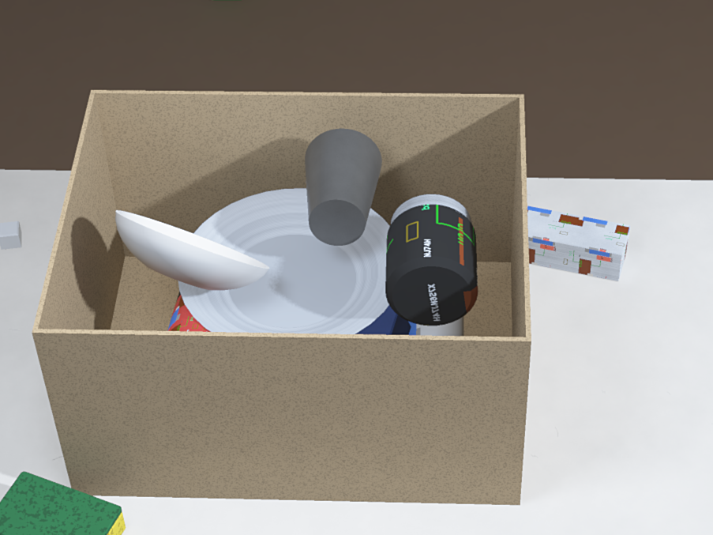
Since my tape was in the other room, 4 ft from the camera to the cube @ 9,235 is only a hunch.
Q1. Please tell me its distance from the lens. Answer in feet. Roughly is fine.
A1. 6

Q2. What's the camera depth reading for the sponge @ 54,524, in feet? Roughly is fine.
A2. 5

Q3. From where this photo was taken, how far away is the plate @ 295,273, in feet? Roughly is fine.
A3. 5

